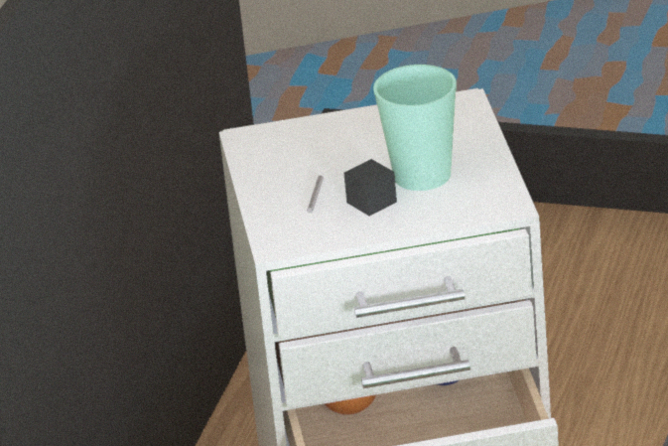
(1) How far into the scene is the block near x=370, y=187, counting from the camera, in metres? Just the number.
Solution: 2.91
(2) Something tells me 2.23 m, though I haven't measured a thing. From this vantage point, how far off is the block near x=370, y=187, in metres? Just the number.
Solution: 2.91
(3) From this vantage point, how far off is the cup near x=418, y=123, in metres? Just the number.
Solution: 2.9
